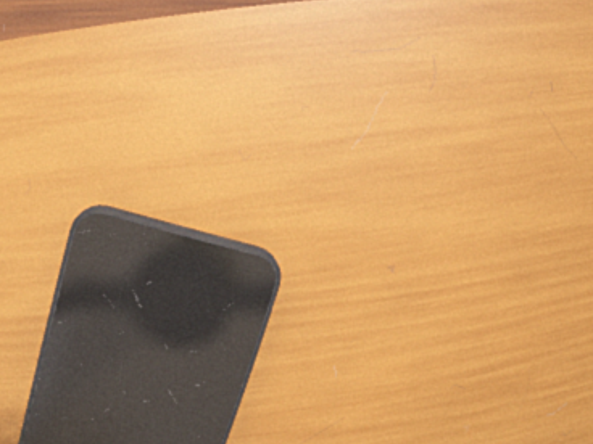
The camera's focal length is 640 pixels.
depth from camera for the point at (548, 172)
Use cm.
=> approx. 22.9 centimeters
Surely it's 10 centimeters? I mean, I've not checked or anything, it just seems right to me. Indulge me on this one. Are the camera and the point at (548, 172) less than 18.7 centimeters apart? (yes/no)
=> no
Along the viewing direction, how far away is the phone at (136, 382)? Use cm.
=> approx. 20.7 centimeters
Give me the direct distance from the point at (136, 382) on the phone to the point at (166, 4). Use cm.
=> approx. 12.6 centimeters
